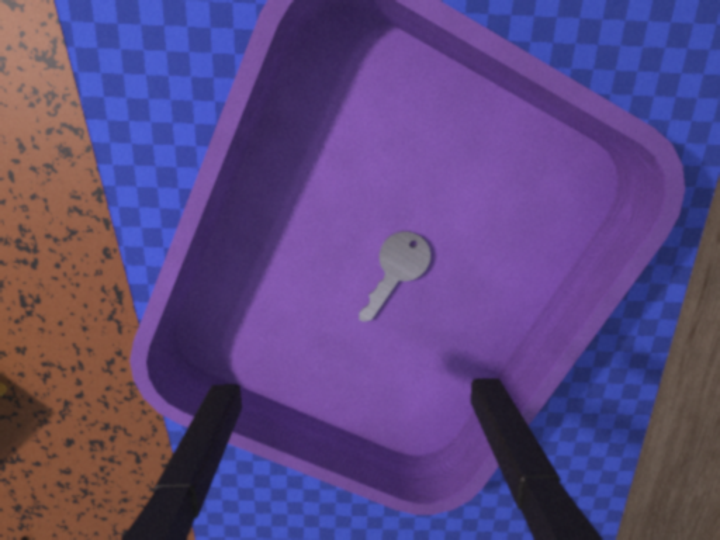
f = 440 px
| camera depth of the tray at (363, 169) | 20.2 cm |
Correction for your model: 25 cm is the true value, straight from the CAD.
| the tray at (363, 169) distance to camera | 25 cm |
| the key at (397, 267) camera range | 26.3 cm |
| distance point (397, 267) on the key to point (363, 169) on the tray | 6.1 cm |
